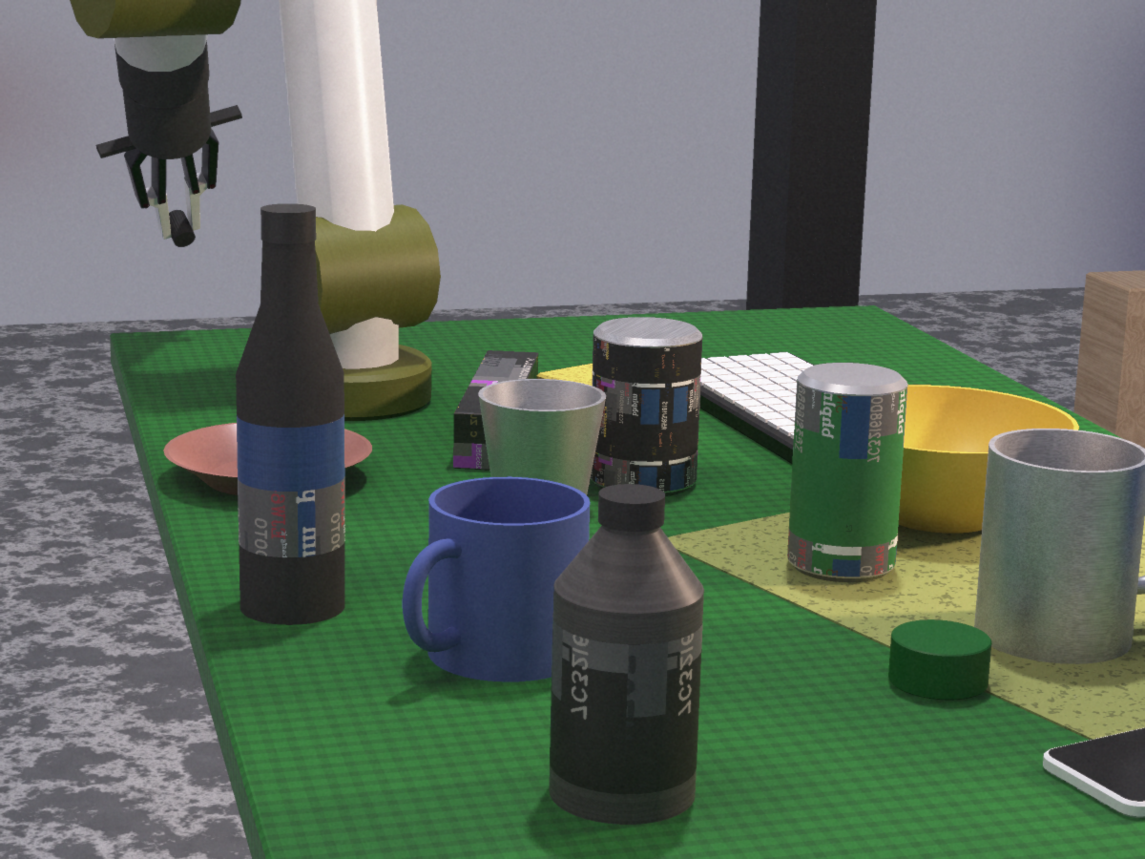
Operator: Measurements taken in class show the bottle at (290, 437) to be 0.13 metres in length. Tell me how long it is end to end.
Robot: 0.13 metres end to end.
